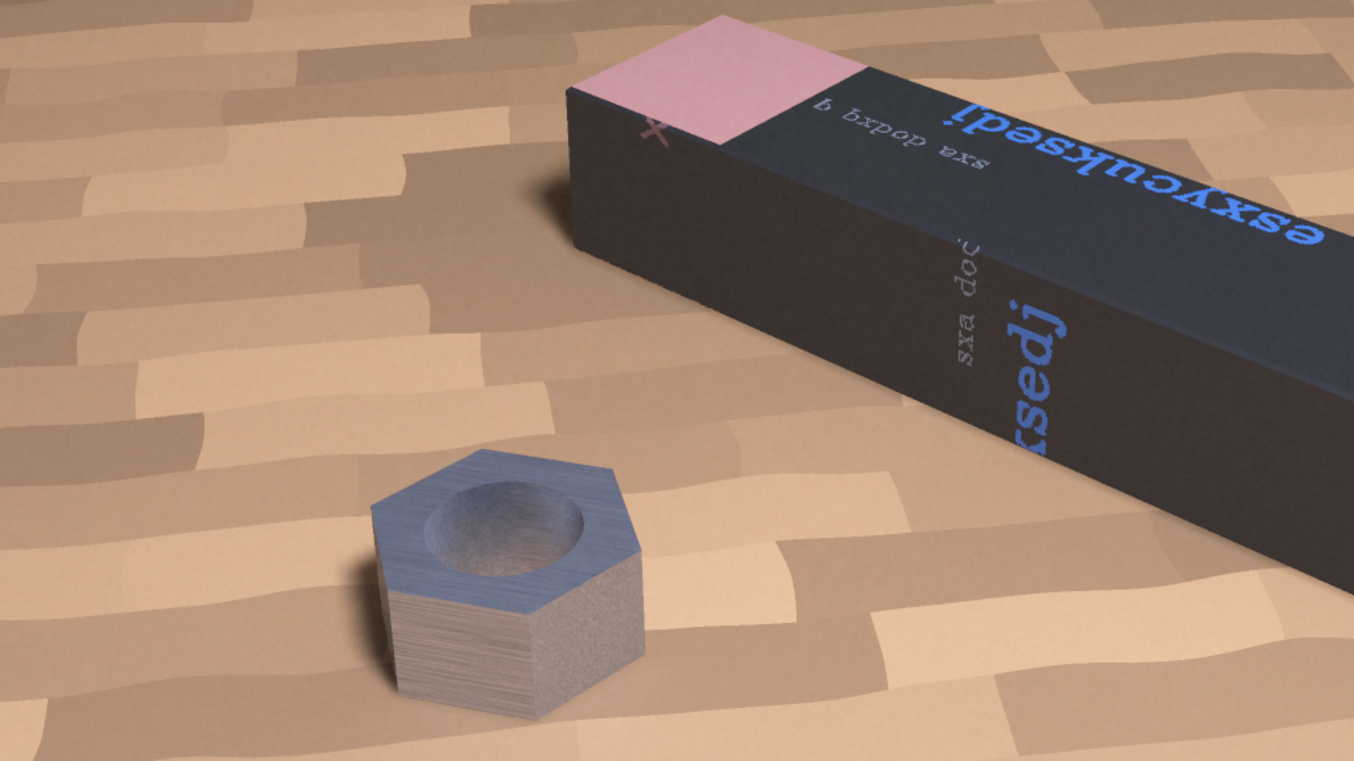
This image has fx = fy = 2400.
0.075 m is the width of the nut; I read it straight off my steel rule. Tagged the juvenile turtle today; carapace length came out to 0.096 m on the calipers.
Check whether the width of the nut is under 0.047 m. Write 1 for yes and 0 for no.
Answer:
0
